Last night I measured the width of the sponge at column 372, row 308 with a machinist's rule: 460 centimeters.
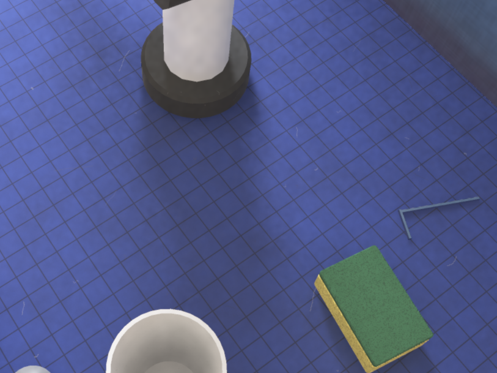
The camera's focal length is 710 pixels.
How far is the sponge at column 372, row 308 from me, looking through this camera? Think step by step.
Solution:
460 centimeters can't be right, so I'll go by the picture.
True span ≈ 6.3 cm
Opposite edges: (339, 327), (403, 289)
Apparent span = √((403 − 339)² + (327 − 289)²) = 74 px
Depth = focal length × true span ÷ apparent span = 710 × 6.3 ÷ 74 = 60.4 cm
